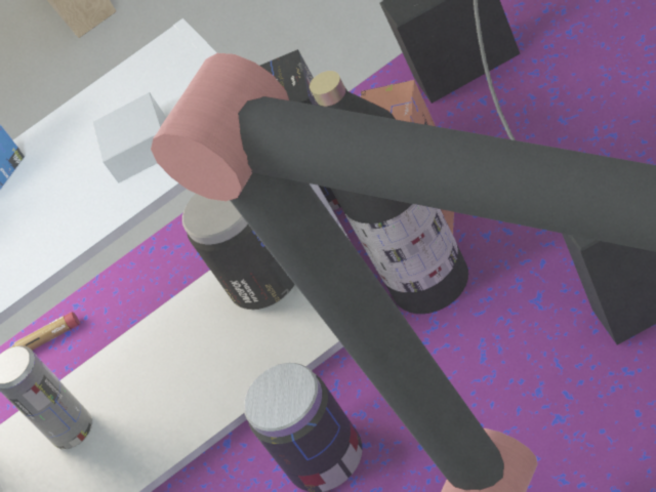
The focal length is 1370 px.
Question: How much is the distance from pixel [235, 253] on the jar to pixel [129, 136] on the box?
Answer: 0.24 meters

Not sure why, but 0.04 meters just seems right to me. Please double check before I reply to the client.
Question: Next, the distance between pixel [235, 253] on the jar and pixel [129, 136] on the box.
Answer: 0.24 meters

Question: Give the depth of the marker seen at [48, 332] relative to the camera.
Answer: 1.64 meters

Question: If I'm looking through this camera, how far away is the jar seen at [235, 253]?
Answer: 1.46 meters

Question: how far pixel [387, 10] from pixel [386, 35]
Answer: 1.65 meters

